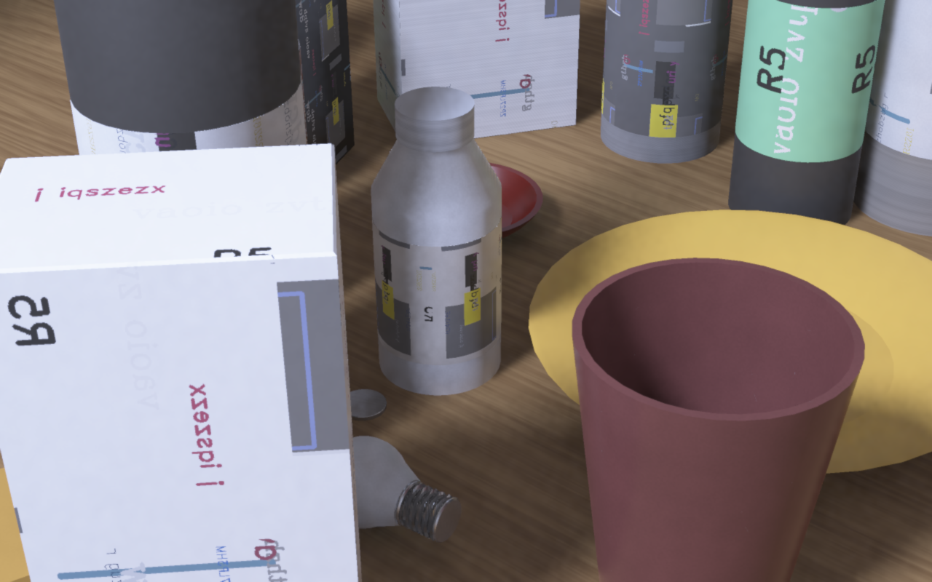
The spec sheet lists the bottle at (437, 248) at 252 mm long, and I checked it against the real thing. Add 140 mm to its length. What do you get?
That comes to 392 mm.
